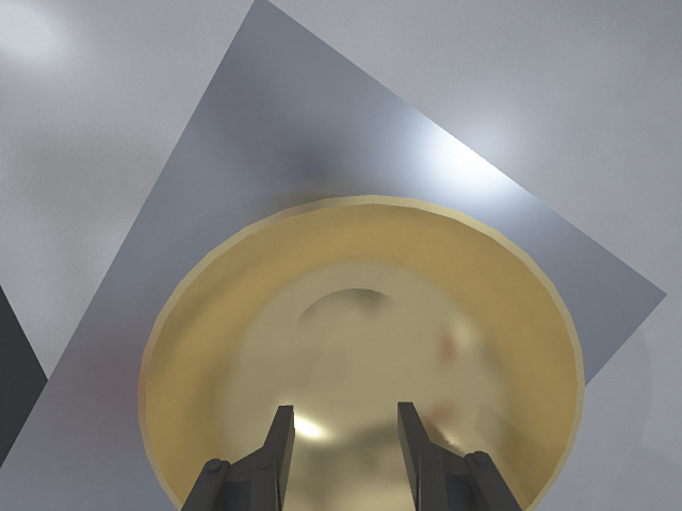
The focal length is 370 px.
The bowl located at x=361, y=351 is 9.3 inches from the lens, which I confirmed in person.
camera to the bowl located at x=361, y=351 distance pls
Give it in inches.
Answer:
9.3 inches
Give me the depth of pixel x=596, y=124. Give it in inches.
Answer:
8.4 inches
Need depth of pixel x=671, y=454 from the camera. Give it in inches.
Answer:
10.6 inches
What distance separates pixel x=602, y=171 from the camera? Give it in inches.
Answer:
8.6 inches
